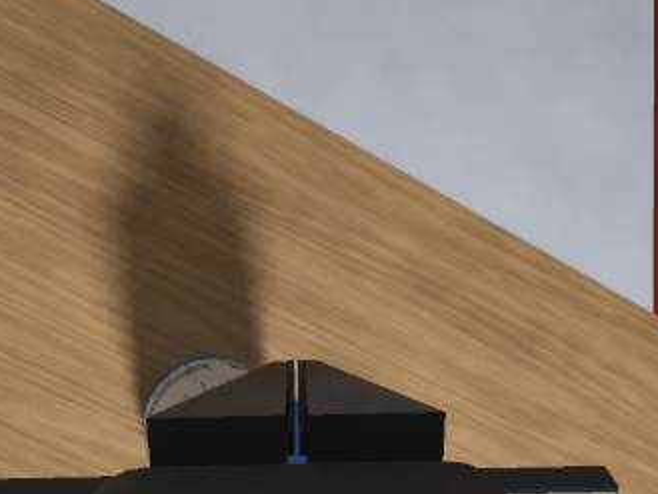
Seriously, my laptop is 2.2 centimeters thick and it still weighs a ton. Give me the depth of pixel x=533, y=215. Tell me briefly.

Around 44.5 centimeters.

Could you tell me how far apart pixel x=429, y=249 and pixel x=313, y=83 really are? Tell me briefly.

That's roughly 11.4 centimeters.

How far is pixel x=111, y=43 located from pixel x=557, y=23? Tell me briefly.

About 26.7 centimeters, straight-line.

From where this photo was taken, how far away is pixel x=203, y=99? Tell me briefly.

It's about 39 centimeters away.

